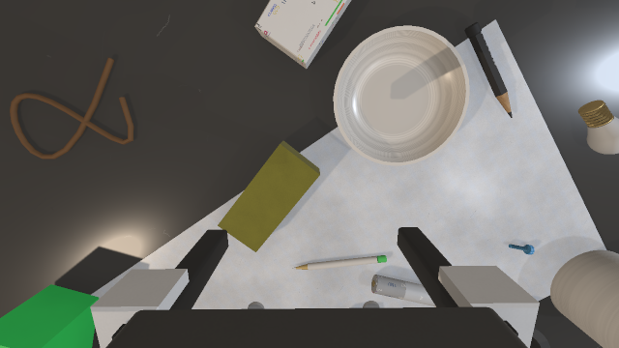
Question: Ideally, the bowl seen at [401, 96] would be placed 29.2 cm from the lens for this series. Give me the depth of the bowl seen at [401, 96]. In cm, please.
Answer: Its depth is about 23.8 cm.

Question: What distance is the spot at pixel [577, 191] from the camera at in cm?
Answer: That's 26 cm.

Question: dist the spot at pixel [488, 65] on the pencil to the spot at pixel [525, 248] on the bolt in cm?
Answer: About 18.3 cm, straight-line.

